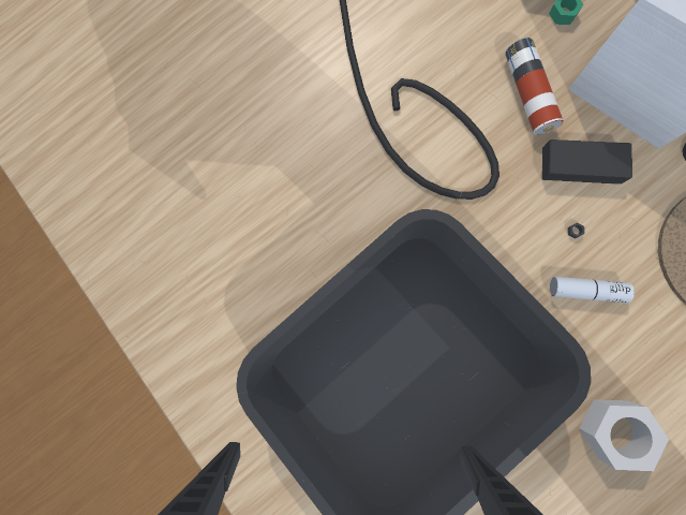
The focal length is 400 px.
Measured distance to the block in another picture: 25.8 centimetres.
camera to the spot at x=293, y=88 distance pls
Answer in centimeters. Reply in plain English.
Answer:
I'd estimate 33.8 centimetres.
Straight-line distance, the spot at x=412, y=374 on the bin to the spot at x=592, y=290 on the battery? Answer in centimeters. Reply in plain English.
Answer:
Close to 13.7 centimetres.
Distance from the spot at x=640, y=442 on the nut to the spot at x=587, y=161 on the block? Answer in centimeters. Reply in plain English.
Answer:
About 19.3 centimetres.
